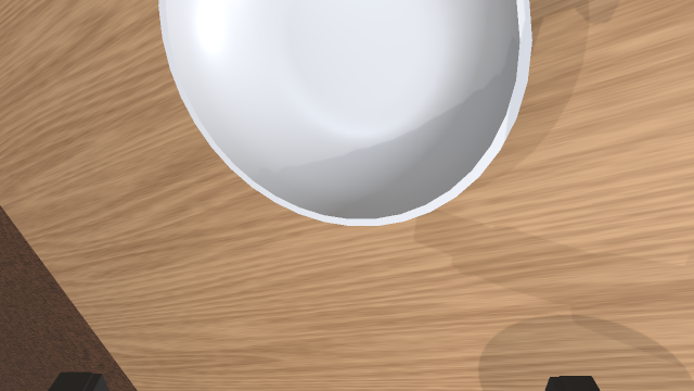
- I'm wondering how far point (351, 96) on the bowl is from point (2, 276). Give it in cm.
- around 273.8 cm
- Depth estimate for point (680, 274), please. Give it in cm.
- around 16.7 cm
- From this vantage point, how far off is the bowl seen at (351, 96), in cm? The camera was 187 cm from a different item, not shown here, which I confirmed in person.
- around 17.8 cm
